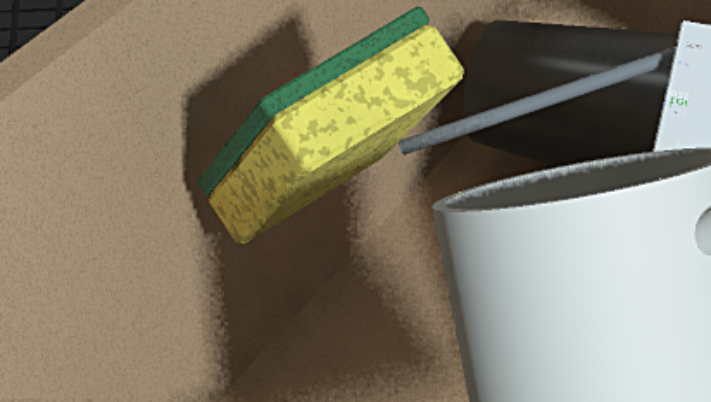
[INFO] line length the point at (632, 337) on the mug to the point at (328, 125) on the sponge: 6.8 inches
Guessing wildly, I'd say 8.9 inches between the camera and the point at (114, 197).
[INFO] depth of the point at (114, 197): 31.5 inches
